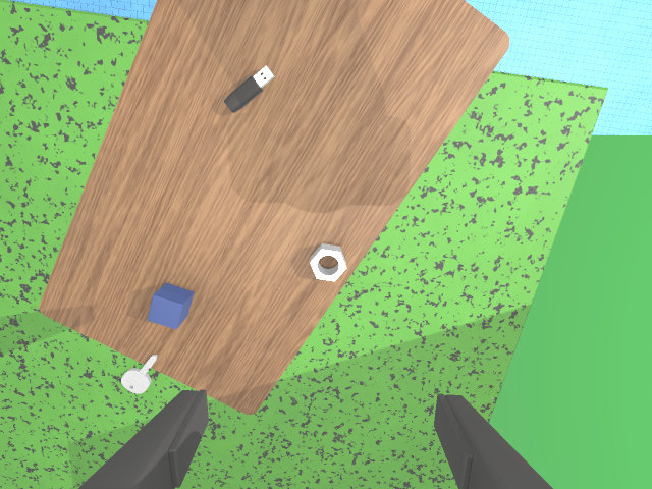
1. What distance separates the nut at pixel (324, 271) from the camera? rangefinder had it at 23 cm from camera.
Based on your figure, 23 cm.
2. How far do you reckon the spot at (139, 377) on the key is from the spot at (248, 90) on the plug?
Straight line: 22.5 cm.
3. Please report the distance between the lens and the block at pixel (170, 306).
The camera is 22.5 cm from the block at pixel (170, 306).
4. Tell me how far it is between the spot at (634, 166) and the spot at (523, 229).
42.1 cm
